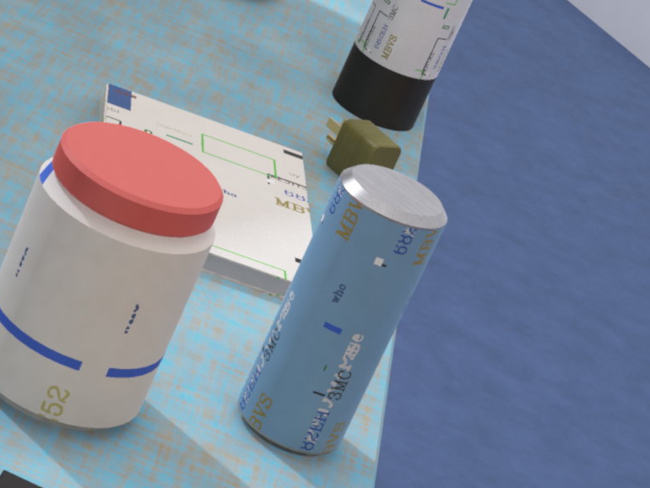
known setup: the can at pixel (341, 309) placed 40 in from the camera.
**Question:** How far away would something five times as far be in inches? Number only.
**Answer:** 200

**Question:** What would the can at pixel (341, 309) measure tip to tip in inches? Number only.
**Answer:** 5.5

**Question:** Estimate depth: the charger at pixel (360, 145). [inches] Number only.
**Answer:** 53.8

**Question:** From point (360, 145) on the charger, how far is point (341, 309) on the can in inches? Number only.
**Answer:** 14.1

